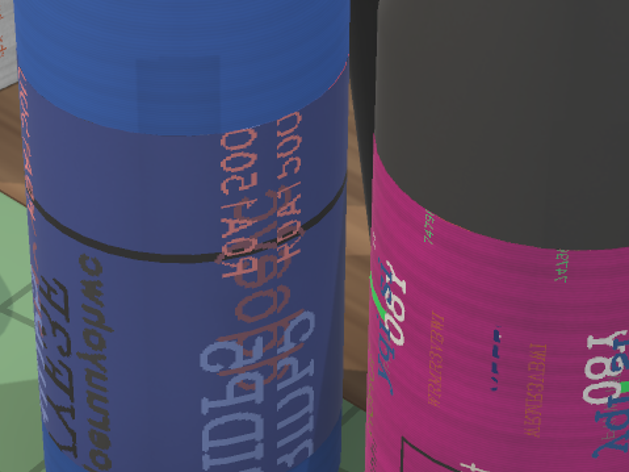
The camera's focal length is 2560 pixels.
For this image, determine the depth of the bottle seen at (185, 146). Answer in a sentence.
It's about 17.3 inches away.
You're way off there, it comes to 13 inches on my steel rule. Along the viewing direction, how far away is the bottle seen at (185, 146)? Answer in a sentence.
The camera is 13 inches from the bottle seen at (185, 146).
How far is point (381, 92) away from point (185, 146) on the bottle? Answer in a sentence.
It comes to 1.7 inches.
